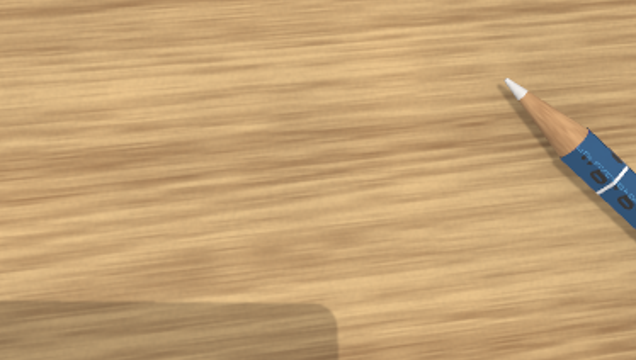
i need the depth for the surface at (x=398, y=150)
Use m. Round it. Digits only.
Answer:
0.16
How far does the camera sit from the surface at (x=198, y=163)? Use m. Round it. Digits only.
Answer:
0.15
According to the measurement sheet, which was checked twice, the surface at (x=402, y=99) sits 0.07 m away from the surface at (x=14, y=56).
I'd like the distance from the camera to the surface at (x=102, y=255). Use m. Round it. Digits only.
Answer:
0.16
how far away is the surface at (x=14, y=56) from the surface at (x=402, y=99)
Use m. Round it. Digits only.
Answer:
0.07
